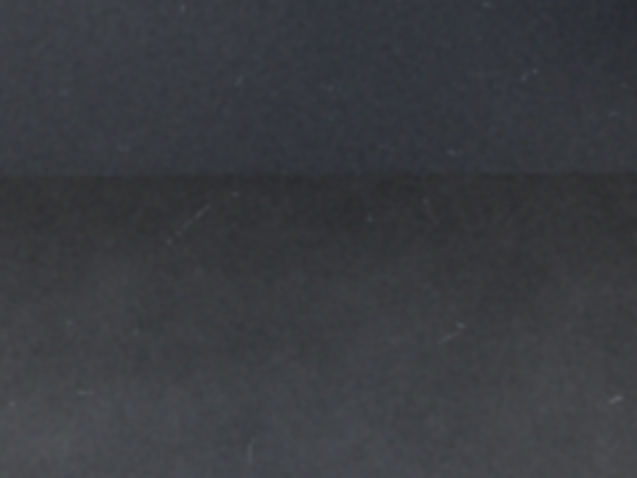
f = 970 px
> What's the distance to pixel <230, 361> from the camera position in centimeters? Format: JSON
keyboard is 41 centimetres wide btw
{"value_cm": 57.5}
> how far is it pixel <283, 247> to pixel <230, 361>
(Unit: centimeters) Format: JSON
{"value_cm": 9}
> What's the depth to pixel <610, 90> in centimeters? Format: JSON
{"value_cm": 58.8}
